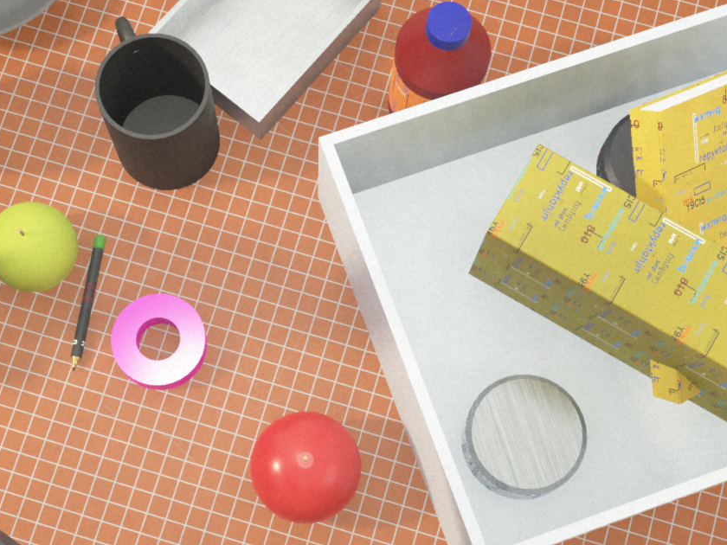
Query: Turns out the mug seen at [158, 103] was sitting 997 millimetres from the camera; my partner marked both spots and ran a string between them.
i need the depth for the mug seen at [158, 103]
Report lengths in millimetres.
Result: 997 millimetres
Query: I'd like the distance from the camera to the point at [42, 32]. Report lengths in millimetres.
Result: 1014 millimetres
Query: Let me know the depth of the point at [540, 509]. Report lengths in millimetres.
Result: 924 millimetres
